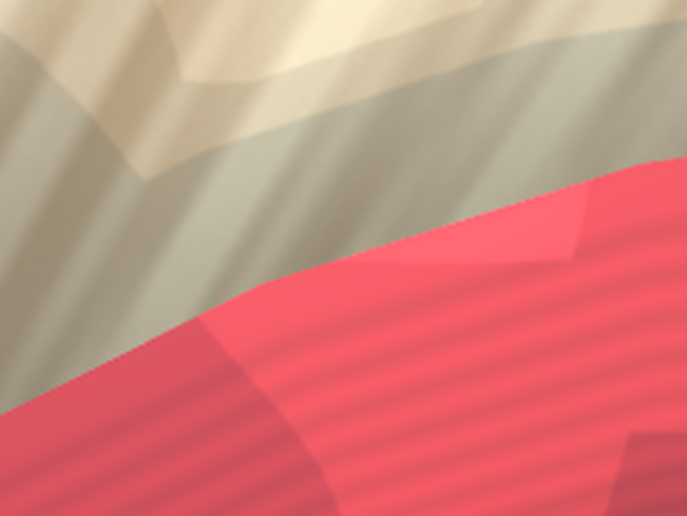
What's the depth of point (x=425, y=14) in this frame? 9.7 cm
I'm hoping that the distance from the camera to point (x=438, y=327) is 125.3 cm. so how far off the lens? 9 cm
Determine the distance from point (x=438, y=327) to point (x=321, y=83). 1.8 cm
